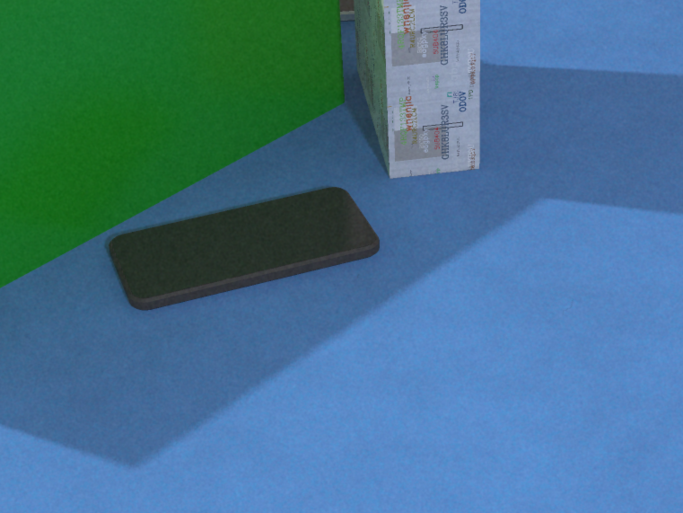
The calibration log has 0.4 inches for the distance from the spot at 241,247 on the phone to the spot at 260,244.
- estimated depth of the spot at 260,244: 32.1 inches.
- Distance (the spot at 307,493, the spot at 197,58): 11.3 inches.
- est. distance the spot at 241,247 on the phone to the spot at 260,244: 0.4 inches.
